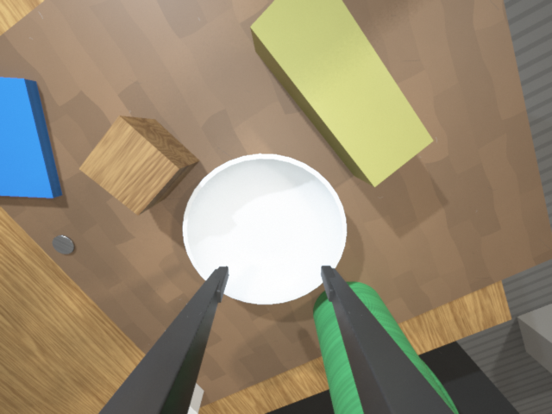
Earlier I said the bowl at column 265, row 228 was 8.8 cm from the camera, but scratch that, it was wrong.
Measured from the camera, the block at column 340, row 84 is 14.1 cm away.
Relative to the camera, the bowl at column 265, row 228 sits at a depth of 21.1 cm.
